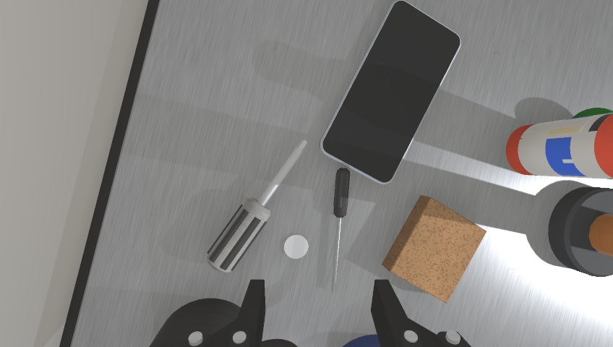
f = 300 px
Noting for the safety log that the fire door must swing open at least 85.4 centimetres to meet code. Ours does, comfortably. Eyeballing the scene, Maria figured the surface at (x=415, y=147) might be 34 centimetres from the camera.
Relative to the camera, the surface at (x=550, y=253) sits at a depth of 31.6 centimetres.
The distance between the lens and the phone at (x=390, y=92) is 27.9 centimetres.
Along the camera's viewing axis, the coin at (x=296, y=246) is 28 centimetres out.
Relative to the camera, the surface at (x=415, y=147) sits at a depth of 29.3 centimetres.
